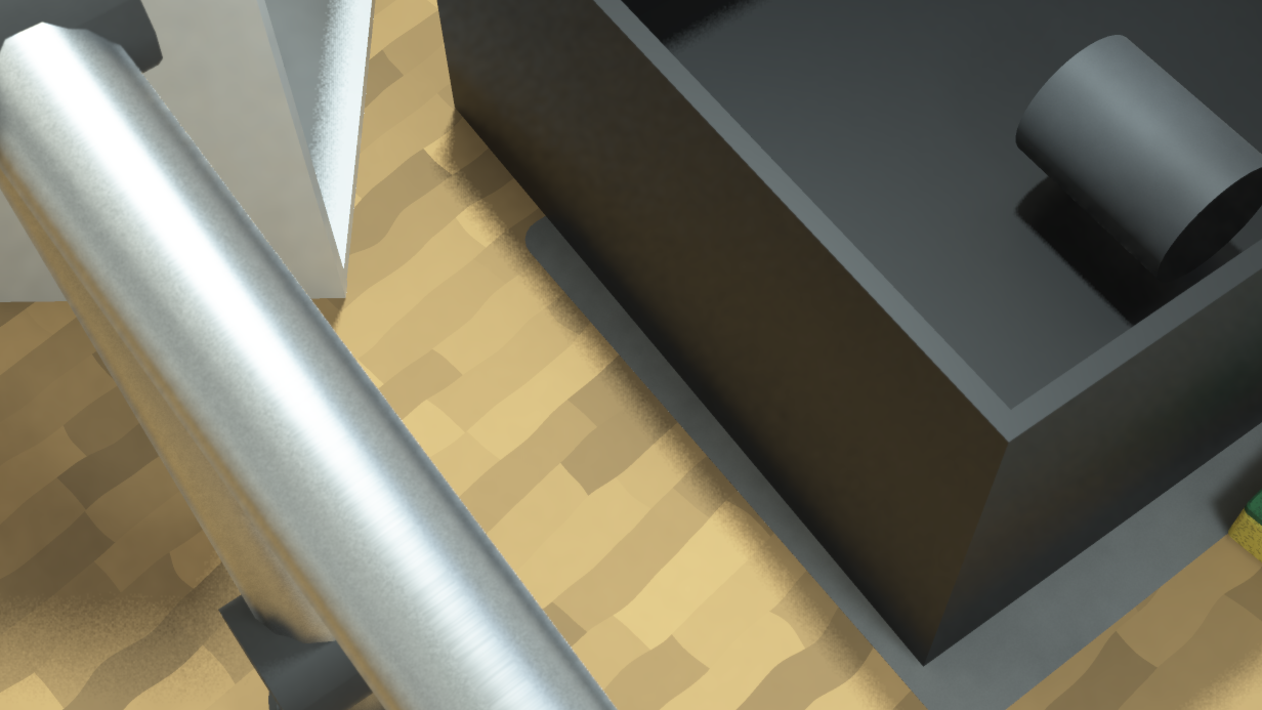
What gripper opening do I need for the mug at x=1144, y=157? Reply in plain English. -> I'd put it at 73 millimeters.
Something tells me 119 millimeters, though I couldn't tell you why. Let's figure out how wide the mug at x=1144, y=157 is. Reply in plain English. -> My estimate is 73 millimeters.
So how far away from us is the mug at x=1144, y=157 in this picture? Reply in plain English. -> Its depth is about 789 millimeters.
